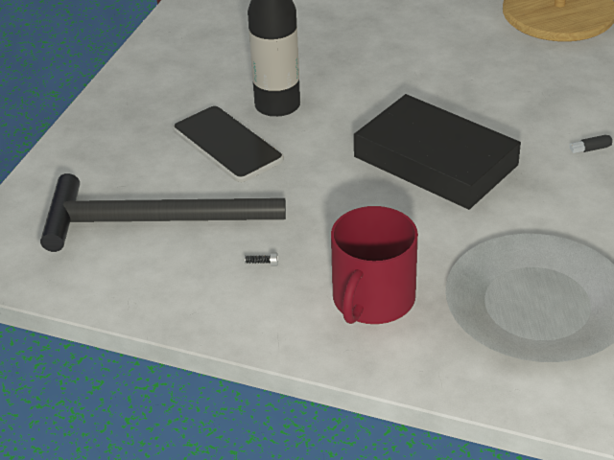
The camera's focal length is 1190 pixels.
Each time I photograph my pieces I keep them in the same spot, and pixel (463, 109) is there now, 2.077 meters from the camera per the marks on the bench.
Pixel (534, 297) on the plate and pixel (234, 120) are 0.638 meters apart.
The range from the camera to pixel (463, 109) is 2.077 meters.
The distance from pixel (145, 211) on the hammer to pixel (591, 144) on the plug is 0.736 meters.
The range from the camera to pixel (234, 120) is 2.057 meters.
